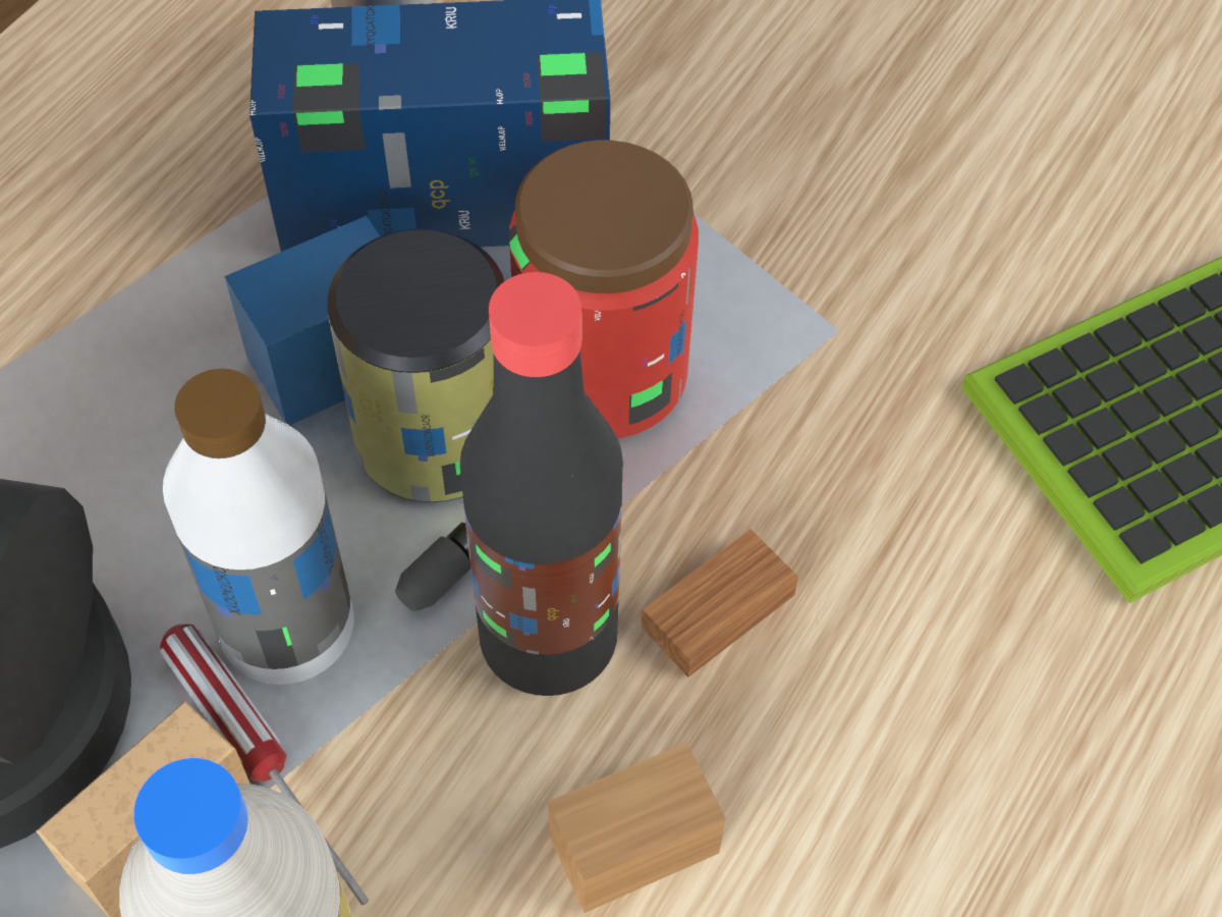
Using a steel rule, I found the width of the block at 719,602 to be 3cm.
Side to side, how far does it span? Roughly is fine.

3cm

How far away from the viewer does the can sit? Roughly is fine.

~62cm

